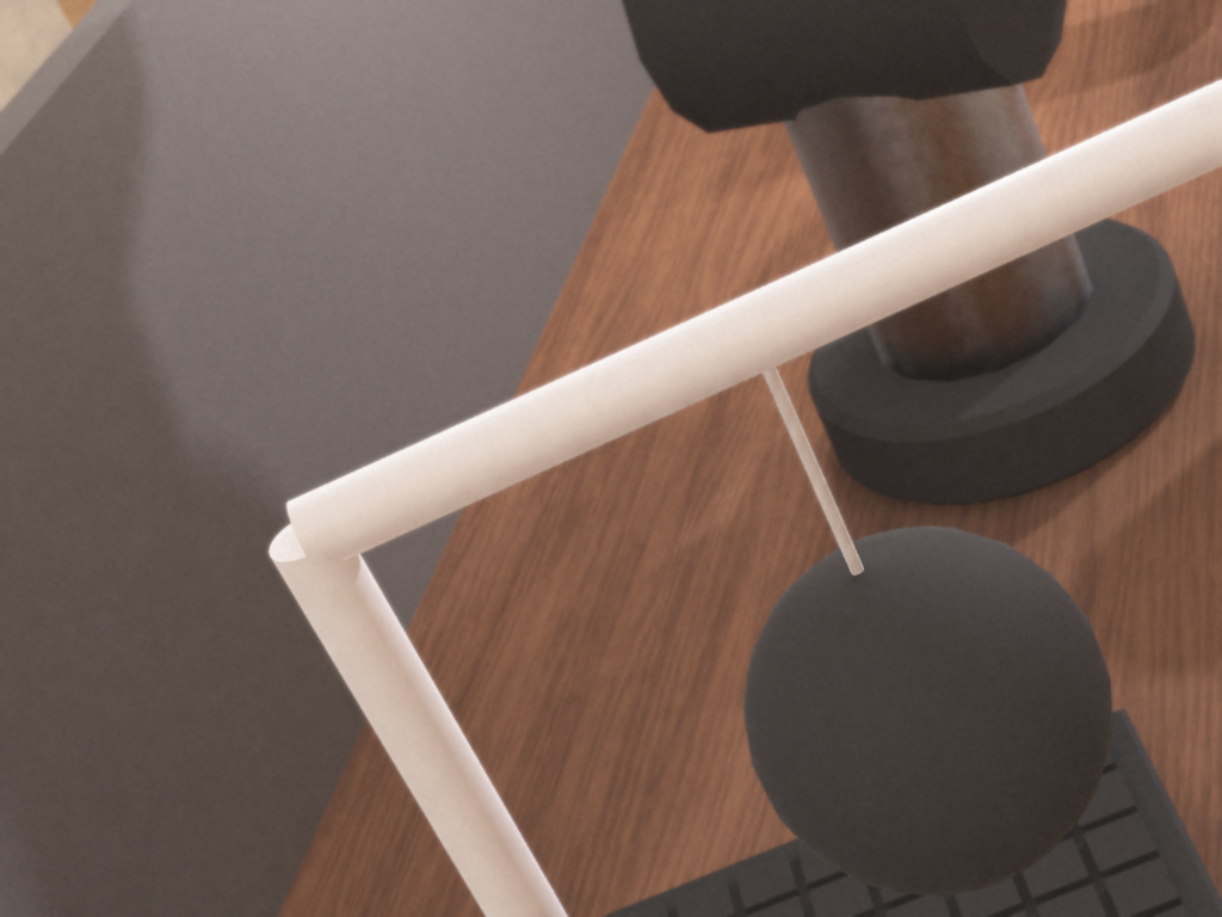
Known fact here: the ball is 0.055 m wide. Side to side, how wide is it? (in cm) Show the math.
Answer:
Actual span ≈ 5.5 cm (your figure)
Answer: 5.5 cm
